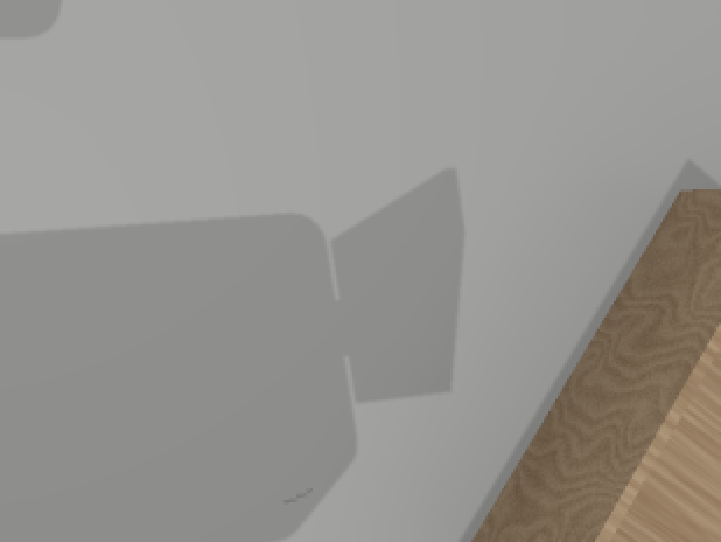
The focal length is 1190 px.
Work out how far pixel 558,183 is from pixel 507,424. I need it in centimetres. 5 centimeters.
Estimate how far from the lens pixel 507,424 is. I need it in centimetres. 24.2 centimeters.
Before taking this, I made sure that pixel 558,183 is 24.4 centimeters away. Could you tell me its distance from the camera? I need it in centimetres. 24.4 centimeters.
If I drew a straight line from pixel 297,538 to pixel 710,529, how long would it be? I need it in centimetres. 9.2 centimeters.
